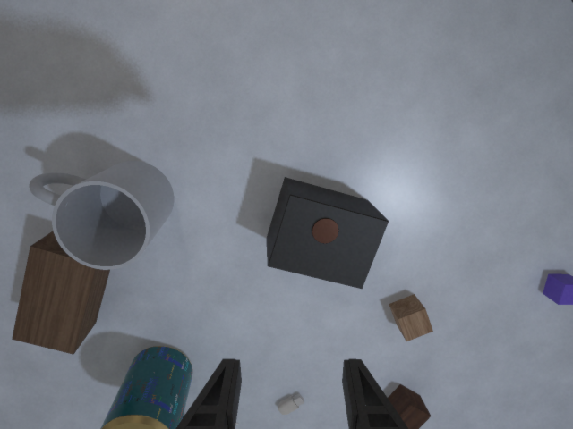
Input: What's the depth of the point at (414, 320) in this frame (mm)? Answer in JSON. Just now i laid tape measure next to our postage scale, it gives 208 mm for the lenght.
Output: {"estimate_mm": 427}
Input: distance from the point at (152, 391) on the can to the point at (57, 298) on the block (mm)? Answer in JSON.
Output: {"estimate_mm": 131}
